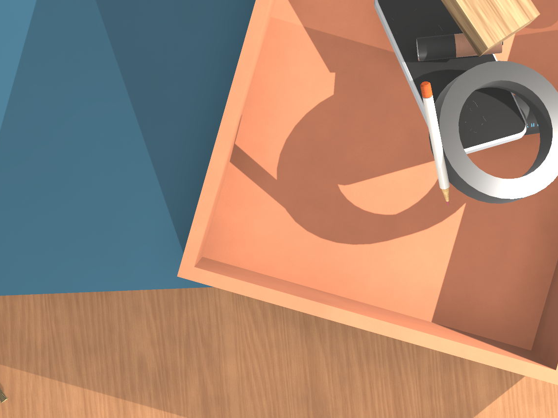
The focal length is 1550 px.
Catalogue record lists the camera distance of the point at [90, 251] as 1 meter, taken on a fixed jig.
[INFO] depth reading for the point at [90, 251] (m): 1
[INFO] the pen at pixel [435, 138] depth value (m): 0.904
